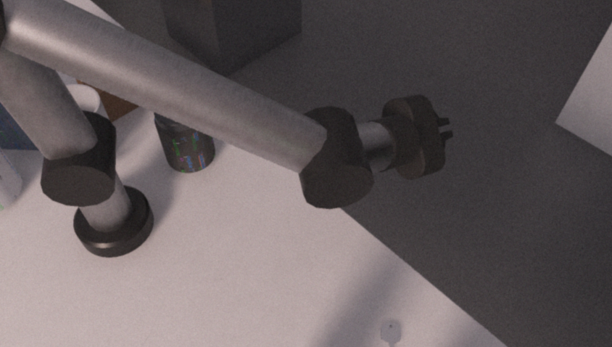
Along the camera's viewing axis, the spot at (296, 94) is 1.895 meters out.
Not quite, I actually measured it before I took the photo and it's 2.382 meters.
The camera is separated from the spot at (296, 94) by 2.382 meters.
